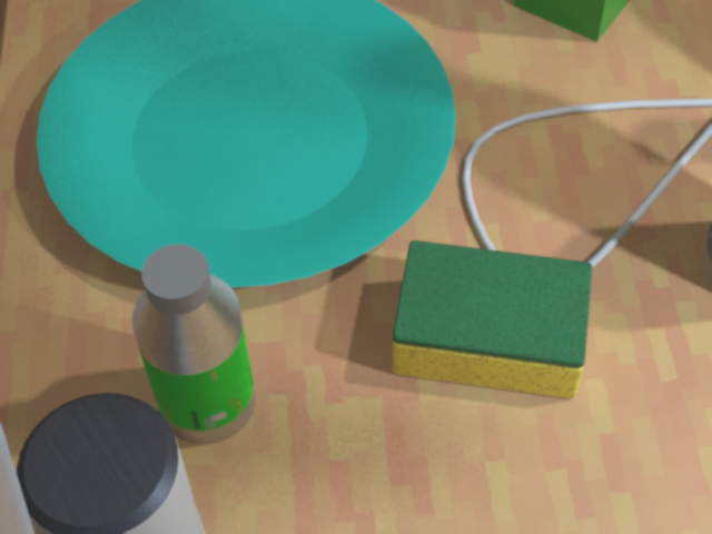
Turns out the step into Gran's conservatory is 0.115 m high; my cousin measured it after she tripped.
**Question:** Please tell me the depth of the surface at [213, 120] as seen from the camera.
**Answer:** 0.759 m

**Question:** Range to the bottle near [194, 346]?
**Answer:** 0.564 m

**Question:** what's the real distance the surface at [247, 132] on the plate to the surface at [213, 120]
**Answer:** 0.024 m

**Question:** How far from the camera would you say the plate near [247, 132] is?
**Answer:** 0.752 m

